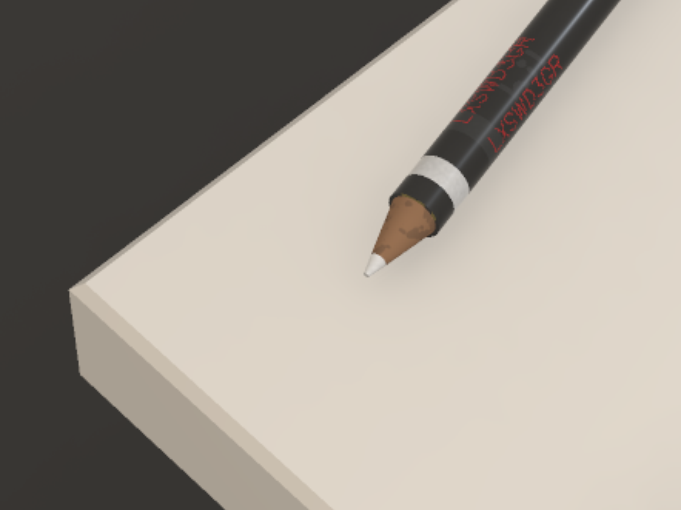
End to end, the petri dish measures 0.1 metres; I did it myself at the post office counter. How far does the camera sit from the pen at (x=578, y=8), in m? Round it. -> 0.55 metres
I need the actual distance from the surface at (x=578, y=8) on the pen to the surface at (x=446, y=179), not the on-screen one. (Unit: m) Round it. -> 0.04 metres
